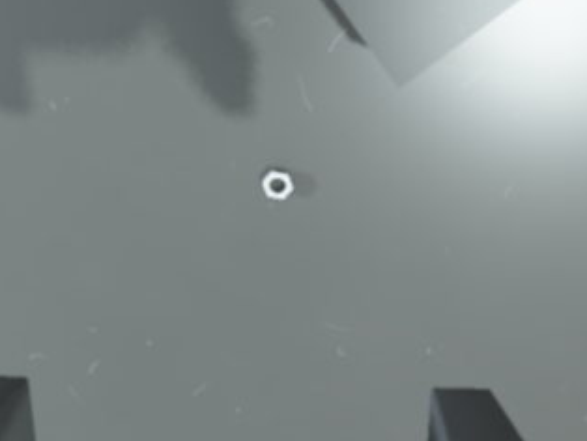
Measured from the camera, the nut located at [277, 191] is 249 millimeters away.
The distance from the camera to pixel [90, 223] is 263 millimeters.
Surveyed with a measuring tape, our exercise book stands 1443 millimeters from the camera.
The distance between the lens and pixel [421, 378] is 289 millimeters.
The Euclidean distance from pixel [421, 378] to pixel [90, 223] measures 157 millimeters.
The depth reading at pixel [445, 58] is 225 millimeters.
